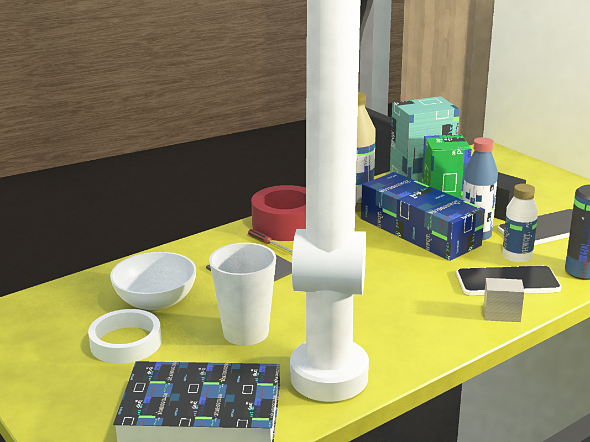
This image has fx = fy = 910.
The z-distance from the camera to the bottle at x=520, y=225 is 1354 millimeters.
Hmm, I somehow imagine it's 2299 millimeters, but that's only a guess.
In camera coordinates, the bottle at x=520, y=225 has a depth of 1354 millimeters.
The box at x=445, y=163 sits 1479 millimeters from the camera.
